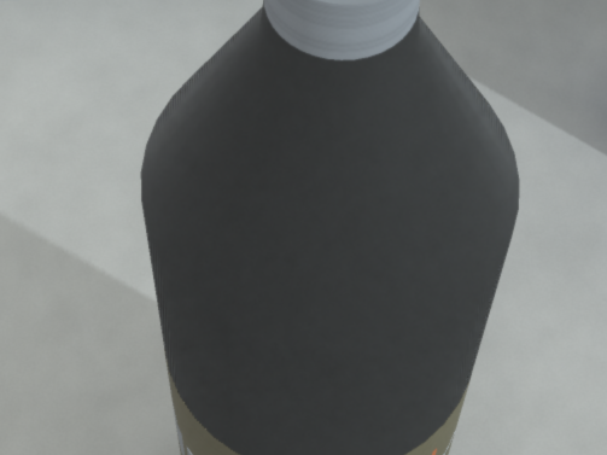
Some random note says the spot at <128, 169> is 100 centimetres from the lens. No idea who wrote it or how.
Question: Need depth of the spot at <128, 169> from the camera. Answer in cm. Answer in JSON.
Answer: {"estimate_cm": 59.5}

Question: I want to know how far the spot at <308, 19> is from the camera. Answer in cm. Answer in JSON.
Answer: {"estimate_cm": 24.8}

